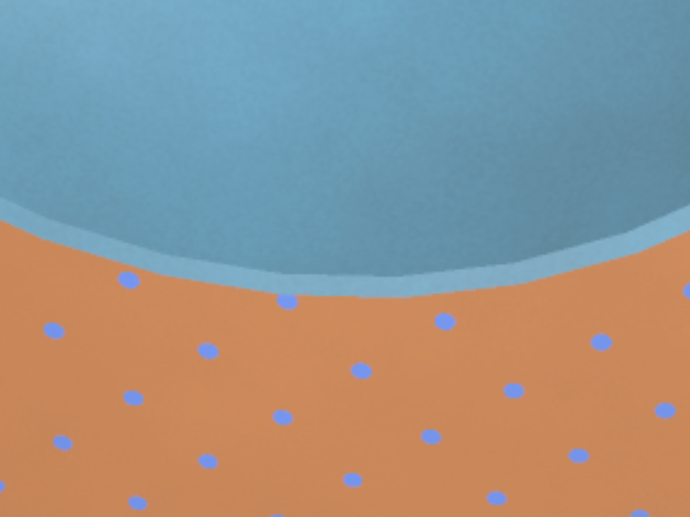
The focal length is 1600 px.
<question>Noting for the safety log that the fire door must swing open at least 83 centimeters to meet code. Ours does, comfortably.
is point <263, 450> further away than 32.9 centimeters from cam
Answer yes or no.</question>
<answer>No.</answer>
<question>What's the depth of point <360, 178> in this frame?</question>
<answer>About 18.9 centimeters.</answer>
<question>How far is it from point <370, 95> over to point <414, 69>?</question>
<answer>About 0.6 centimeters.</answer>
